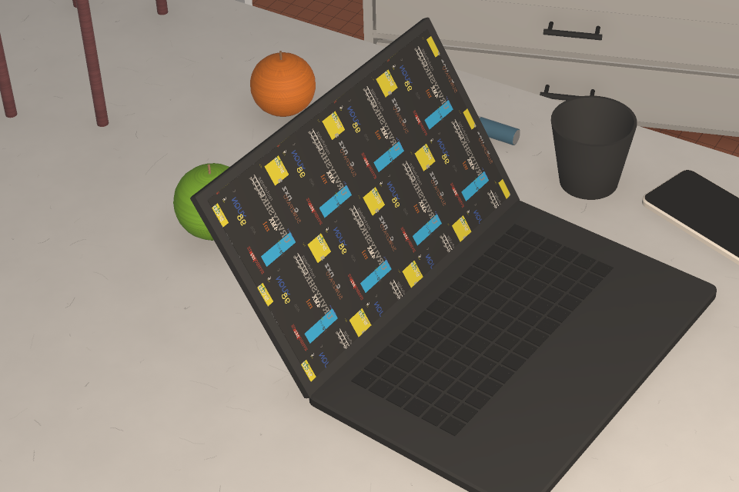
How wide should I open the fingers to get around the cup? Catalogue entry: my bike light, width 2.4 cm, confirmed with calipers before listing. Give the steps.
Depth ≈ 154.8 cm
Edge pixels: (553, 135), (626, 158)
Span in pixels = √((626 − 553)² + (158 − 135)²) = 77 px
Focal length ≈ 1570 px
True span = depth × span in pixels ÷ focal length = 154.8 × 77 ÷ 1570 = 7.6 cm
